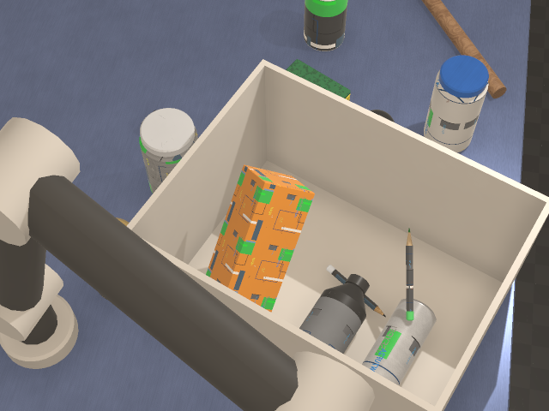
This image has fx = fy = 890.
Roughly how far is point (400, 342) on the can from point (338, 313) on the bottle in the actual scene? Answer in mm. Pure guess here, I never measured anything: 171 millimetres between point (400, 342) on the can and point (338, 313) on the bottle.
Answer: 84 millimeters
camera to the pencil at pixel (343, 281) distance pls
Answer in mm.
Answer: 1200 millimeters
